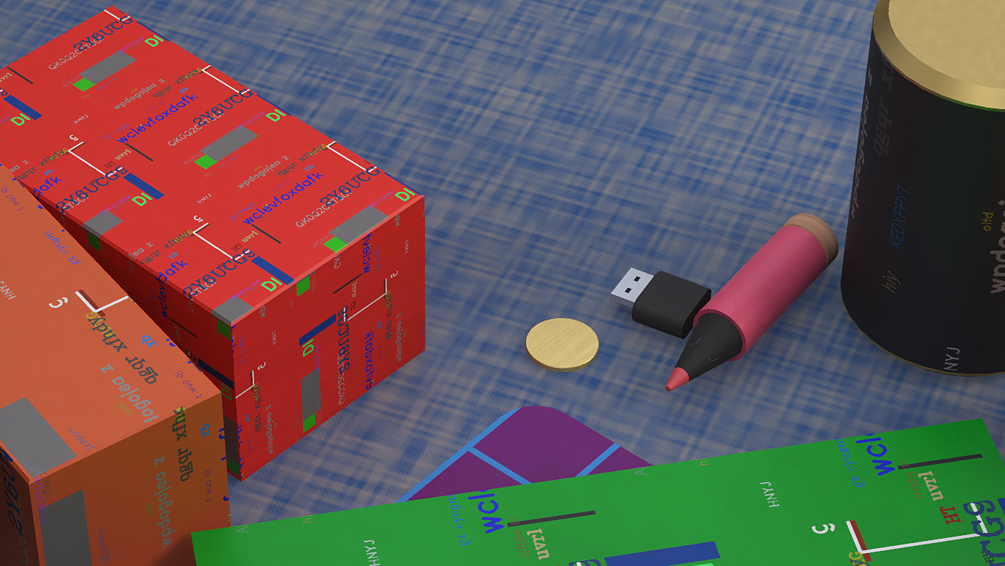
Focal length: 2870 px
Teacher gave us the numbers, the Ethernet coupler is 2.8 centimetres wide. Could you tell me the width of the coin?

2.2 centimetres.

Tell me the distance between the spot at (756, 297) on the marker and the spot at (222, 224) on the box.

16.6 centimetres.

